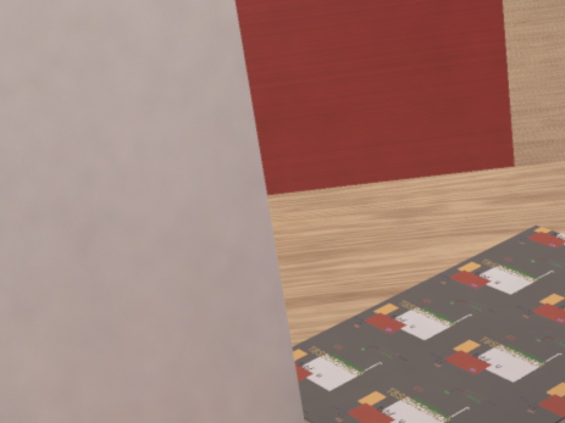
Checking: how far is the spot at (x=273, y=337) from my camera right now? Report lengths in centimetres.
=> 46.3
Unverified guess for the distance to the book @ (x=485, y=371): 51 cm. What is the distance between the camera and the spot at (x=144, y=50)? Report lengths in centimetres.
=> 37
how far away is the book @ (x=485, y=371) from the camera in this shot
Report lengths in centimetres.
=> 51.1
